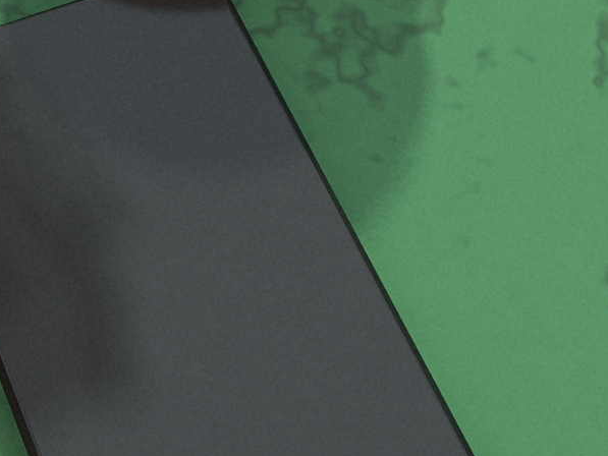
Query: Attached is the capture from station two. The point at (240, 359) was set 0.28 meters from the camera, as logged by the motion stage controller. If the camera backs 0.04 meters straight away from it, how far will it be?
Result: 0.32 meters.
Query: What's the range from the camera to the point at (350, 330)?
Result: 0.284 meters.
